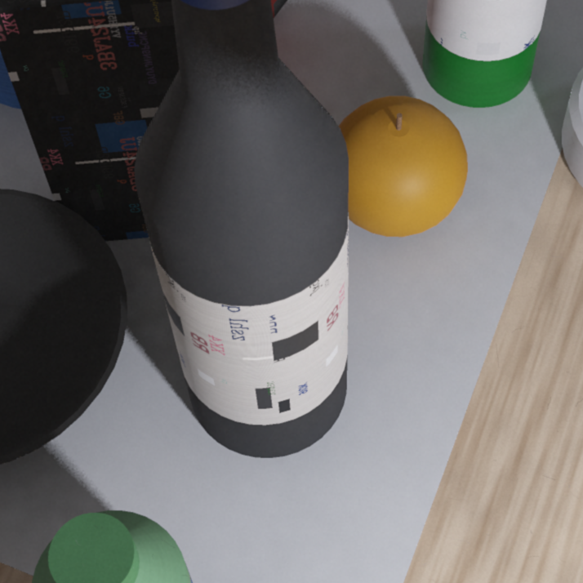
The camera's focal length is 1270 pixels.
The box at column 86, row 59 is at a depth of 20.6 inches.
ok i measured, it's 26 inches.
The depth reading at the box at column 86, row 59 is 26 inches.
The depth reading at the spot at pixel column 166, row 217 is 21.3 inches.
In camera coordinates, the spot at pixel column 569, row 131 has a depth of 32.1 inches.
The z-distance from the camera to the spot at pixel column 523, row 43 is 32.1 inches.
